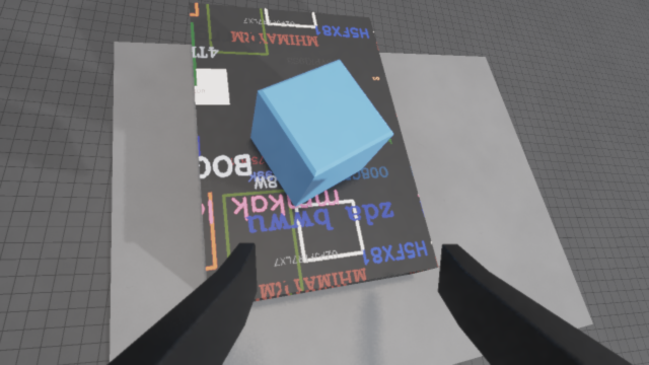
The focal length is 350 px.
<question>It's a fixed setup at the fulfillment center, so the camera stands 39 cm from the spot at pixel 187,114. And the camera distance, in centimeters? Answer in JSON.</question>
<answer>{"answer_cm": 39}</answer>
